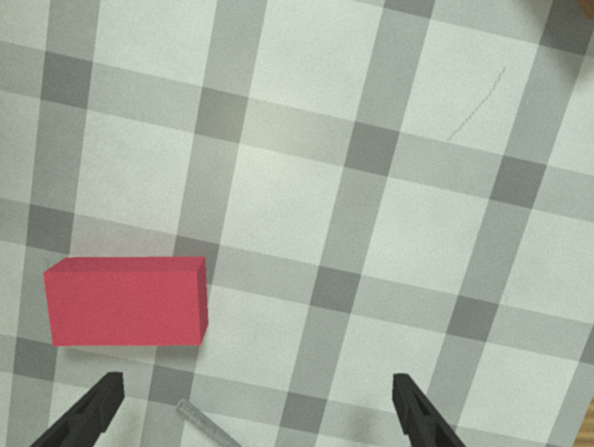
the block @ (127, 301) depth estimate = 162 mm
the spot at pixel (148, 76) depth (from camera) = 161 mm
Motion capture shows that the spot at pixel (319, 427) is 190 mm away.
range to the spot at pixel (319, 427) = 190 mm
